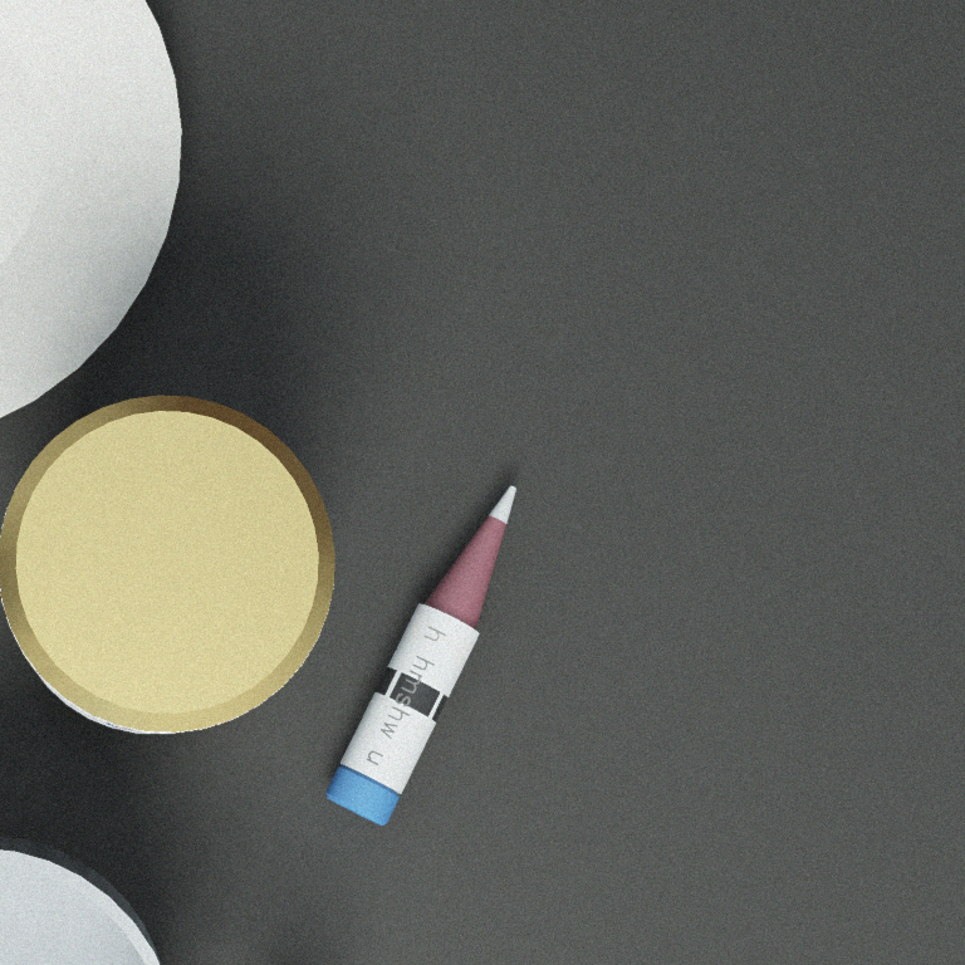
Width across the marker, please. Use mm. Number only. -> 17
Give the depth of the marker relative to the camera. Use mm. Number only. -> 658
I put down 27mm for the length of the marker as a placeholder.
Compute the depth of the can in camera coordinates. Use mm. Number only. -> 566
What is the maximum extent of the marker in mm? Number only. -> 93
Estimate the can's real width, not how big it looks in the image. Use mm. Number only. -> 73
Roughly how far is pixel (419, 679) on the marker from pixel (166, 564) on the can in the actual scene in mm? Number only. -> 117
